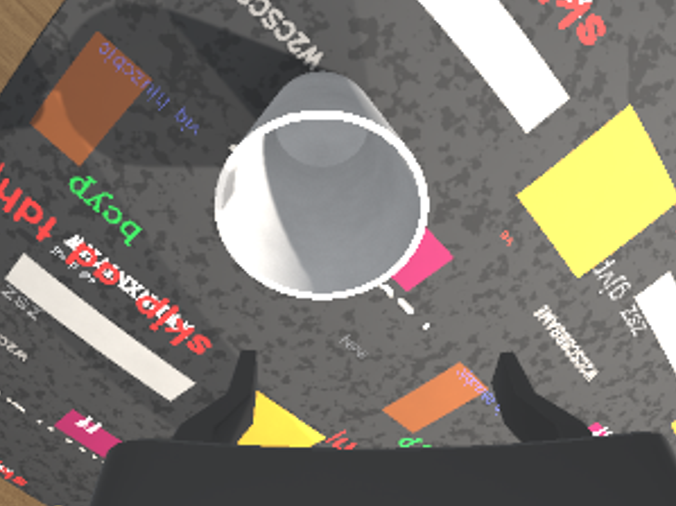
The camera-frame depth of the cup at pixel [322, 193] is 11.9 in.
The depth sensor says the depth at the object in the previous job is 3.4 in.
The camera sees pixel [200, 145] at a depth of 12.5 in.
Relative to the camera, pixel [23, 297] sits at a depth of 14.8 in.
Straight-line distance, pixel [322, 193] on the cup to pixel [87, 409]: 12.3 in.
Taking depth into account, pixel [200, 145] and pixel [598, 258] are 11.1 in apart.
